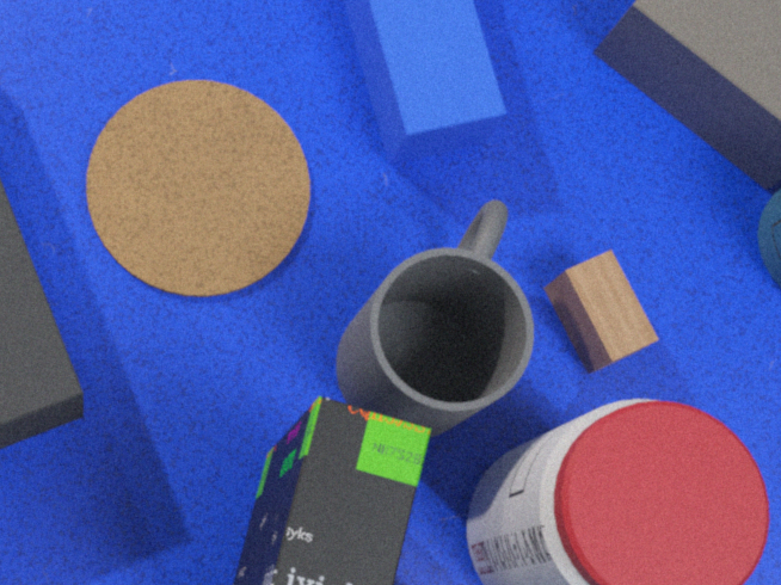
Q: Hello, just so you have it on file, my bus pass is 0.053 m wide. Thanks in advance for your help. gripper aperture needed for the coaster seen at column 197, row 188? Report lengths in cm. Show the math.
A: Depth ≈ 75.0 cm
Edge pixels: (86, 188), (308, 188)
Size in the image = 308 - 86 = 222 px
Focal length ≈ 1650 px
Actual size = depth × size in the image / focal length = 75.0 × 222 / 1650 = 10.1 cm
